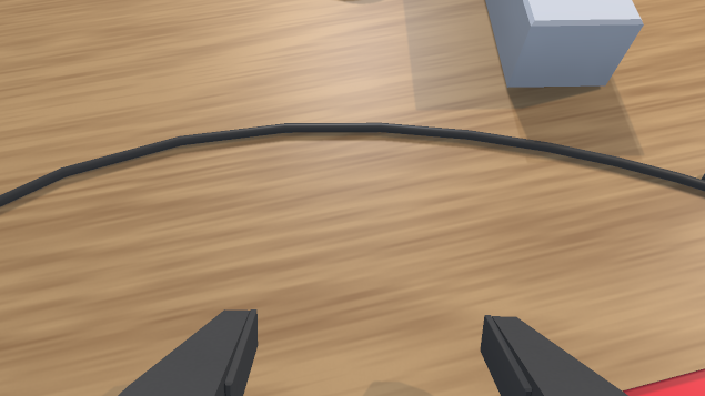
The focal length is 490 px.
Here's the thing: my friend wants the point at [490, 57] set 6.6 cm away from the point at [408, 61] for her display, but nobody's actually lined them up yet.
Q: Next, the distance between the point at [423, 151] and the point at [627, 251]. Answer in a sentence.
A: Measured in 3D, the distance from the point at [423, 151] to the point at [627, 251] is 8.1 cm.
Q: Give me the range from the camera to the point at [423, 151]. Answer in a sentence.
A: The point at [423, 151] has a depth from the camera of 19.4 cm.
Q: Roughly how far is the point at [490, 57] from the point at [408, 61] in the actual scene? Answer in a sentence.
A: The point at [490, 57] and the point at [408, 61] are 3.8 cm apart.
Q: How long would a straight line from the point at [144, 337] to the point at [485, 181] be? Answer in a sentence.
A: A string stretched from the point at [144, 337] to the point at [485, 181] would measure 13.2 cm.
